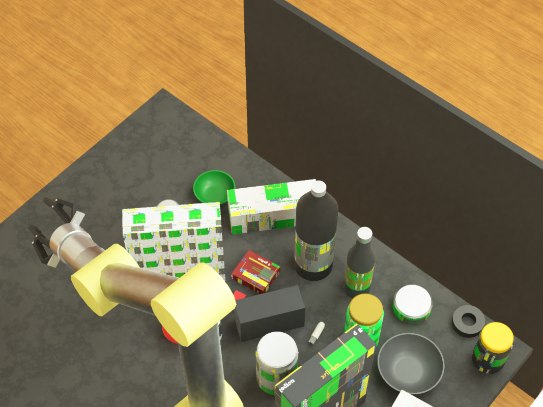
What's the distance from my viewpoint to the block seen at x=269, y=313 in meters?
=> 2.17 m
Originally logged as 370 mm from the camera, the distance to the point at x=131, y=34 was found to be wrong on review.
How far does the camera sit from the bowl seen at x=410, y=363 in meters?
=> 2.2 m
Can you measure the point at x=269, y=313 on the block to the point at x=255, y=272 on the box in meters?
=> 0.15 m
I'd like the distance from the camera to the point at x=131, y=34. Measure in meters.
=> 3.87 m
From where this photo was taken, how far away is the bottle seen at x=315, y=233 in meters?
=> 2.15 m
